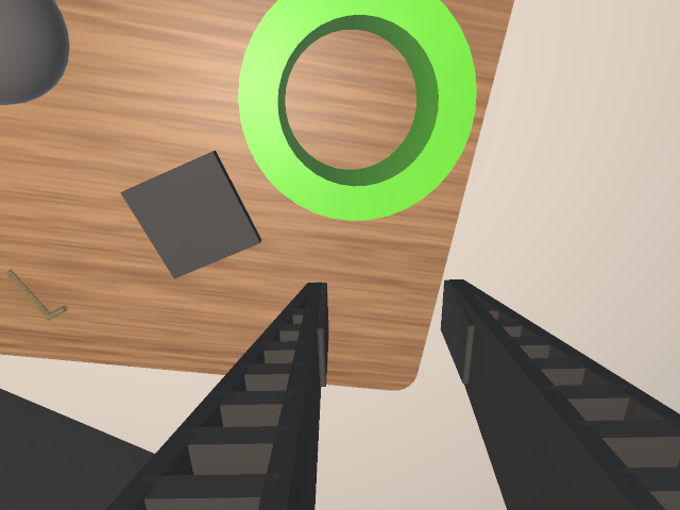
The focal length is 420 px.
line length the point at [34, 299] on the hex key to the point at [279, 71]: 221mm
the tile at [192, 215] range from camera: 256mm
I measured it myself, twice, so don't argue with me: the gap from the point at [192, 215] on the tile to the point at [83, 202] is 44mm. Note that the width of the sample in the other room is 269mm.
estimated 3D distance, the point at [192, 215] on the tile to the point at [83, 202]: 44mm
